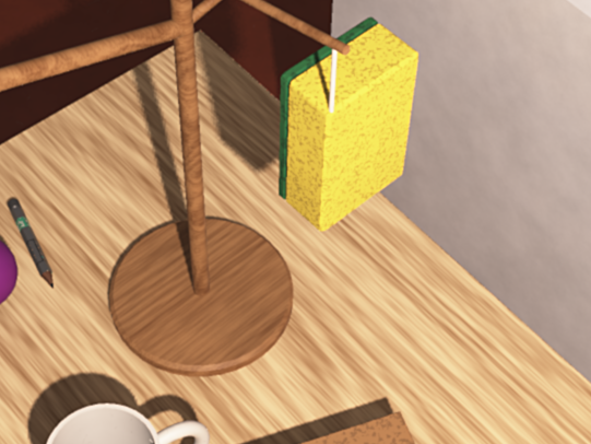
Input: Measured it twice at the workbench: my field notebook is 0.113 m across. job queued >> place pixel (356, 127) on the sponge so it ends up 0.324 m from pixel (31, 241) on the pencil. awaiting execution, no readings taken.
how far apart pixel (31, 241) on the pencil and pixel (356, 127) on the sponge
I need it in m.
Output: 0.385 m
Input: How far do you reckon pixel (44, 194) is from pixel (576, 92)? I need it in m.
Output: 0.438 m
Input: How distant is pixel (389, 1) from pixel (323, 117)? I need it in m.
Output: 0.552 m
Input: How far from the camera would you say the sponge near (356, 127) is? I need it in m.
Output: 0.733 m
